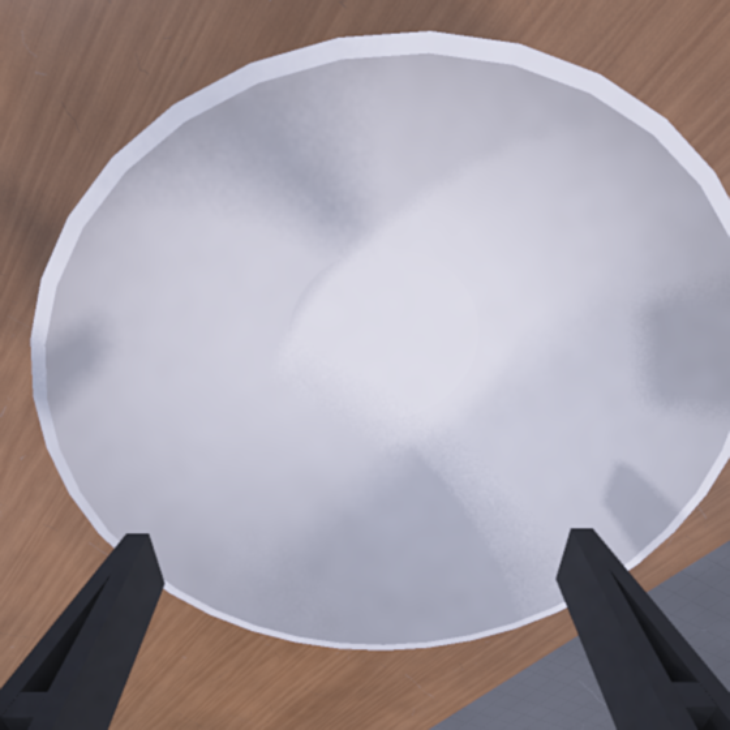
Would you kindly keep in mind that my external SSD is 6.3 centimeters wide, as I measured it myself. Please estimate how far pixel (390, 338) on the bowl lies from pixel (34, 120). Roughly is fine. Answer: 13 centimeters
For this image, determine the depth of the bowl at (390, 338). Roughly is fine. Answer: 17 centimeters
